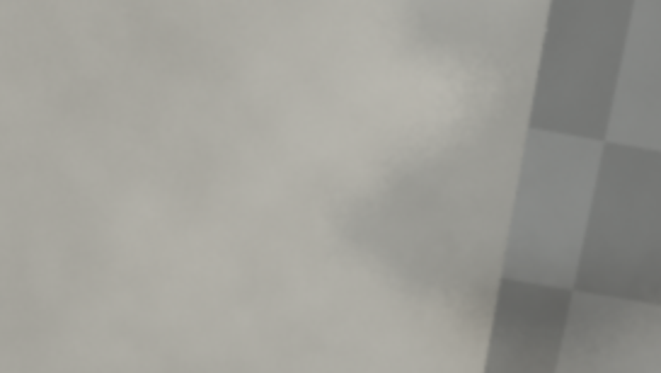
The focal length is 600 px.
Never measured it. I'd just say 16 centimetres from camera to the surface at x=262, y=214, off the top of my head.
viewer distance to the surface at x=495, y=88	14.8 centimetres
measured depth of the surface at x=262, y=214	17.4 centimetres
